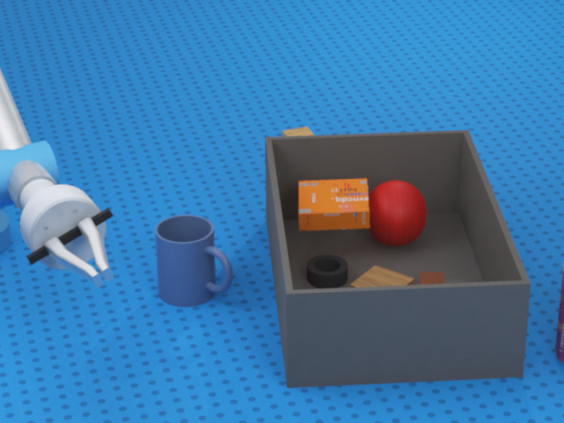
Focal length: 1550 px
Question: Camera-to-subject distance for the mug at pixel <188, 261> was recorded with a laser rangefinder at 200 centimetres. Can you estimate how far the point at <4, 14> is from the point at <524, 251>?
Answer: Approximately 126 centimetres

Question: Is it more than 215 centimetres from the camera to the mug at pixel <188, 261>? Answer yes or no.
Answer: No

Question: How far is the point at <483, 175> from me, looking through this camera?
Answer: Approximately 207 centimetres

